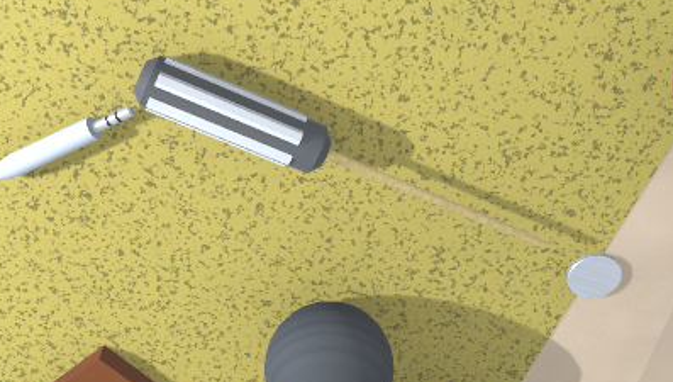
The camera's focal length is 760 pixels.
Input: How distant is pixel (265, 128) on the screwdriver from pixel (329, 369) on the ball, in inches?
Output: About 3.1 in.
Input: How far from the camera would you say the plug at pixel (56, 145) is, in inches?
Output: About 9.3 in.
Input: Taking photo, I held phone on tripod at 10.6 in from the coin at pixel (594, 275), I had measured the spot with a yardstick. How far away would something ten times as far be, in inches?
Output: 106 in.
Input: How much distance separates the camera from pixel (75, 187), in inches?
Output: About 9.9 in.
